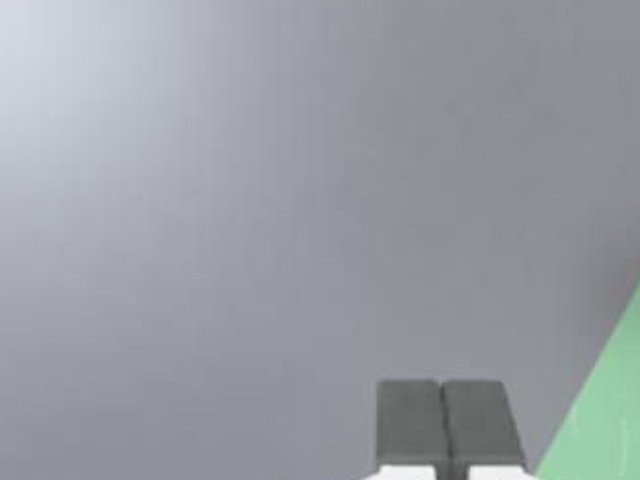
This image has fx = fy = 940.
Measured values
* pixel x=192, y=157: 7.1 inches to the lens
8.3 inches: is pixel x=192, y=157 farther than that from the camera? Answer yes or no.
no
